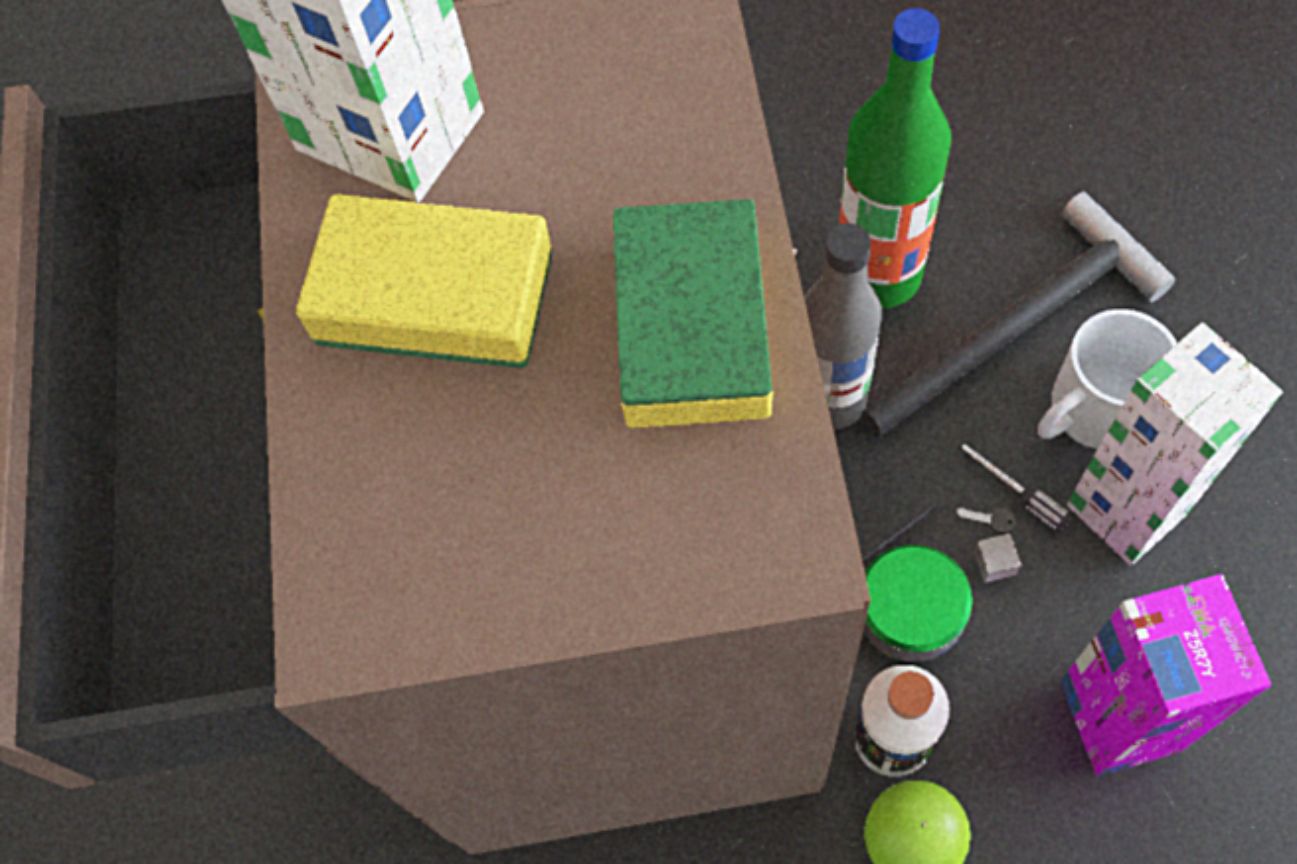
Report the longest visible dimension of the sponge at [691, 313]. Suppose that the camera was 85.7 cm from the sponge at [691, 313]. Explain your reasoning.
Distance from the camera = 85.7 cm, as given
Opposite edges: (684, 205), (698, 422)
Size in pixels = sqrt((698 - 684)^2 + (422 - 205)^2) = 217 px
Focal length: about 1350 px
True size = distance from the camera * size in pixels / focal length = 85.7 * 217 / 1350 = 13.8 cm
